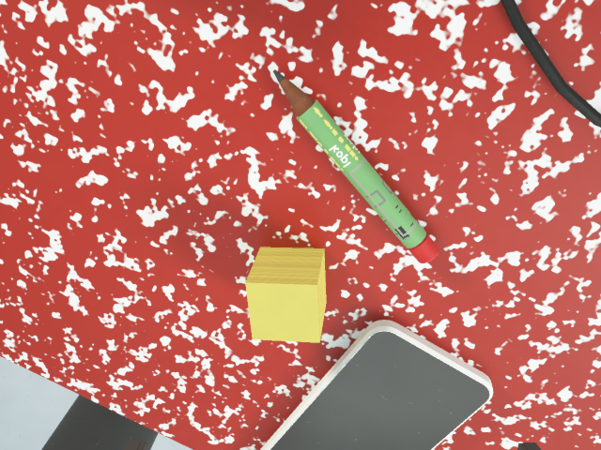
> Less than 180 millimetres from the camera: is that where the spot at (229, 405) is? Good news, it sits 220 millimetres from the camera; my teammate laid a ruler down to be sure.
No
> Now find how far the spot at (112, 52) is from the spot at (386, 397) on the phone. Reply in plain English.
Straight-line distance, the spot at (386, 397) on the phone to the spot at (112, 52): 153 millimetres.
